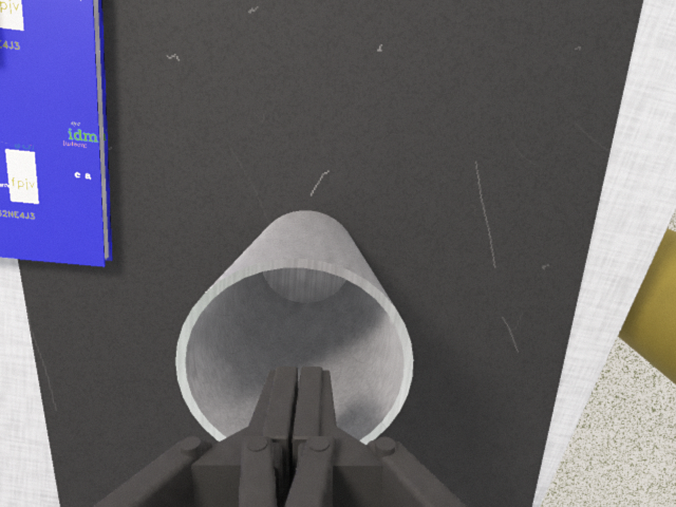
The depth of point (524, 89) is 24.1 centimeters.
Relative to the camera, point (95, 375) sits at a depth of 28.4 centimeters.
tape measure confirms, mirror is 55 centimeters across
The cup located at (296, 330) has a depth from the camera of 24.4 centimeters.
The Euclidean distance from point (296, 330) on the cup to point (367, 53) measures 13.9 centimeters.
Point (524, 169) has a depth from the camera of 25.3 centimeters.
